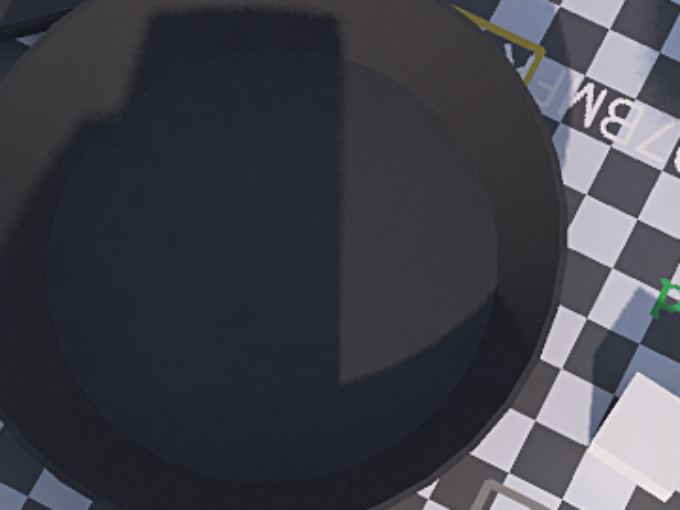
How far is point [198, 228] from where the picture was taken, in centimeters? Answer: Roughly 63.3 cm.
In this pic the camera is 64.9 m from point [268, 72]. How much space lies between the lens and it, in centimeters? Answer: About 64.9 cm, going by the photo. Is 64.9 m a typo?
